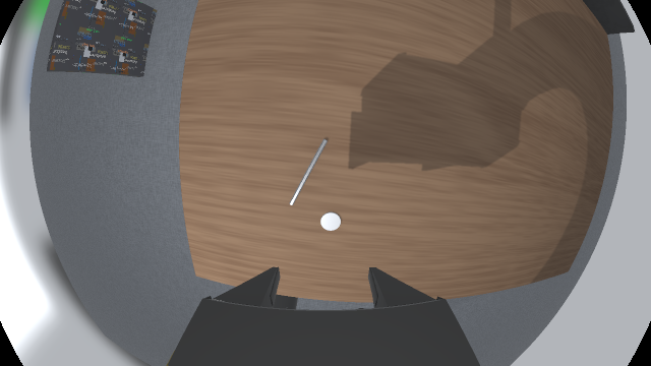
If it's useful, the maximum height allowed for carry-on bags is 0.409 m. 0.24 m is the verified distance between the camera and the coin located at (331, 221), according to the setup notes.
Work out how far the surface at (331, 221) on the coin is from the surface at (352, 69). 0.161 m
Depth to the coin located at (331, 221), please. 0.24 m
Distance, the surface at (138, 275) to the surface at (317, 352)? 2.35 m
